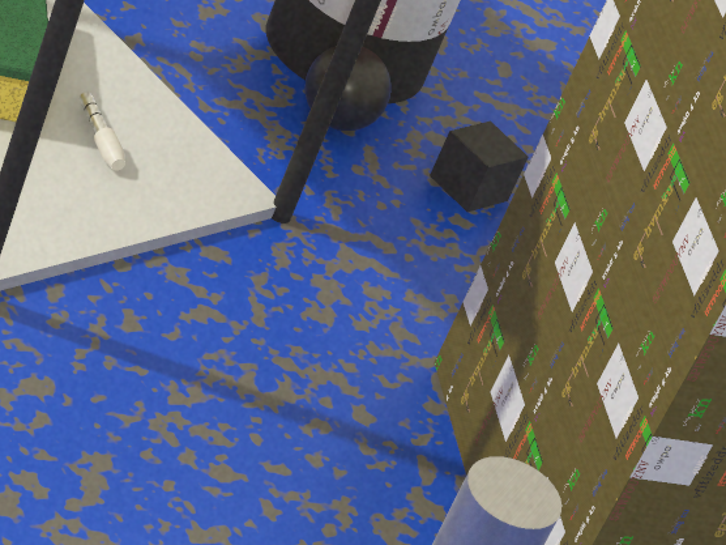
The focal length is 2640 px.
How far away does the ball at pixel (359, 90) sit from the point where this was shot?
Approximately 1.291 metres
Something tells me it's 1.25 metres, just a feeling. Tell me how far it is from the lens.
Approximately 1.291 metres
